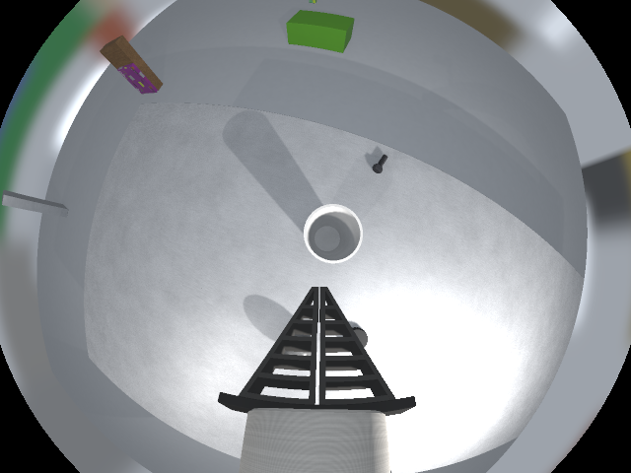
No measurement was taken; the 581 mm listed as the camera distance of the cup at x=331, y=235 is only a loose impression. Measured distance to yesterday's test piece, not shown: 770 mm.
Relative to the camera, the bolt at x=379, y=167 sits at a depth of 320 mm.
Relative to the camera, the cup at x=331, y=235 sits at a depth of 323 mm.
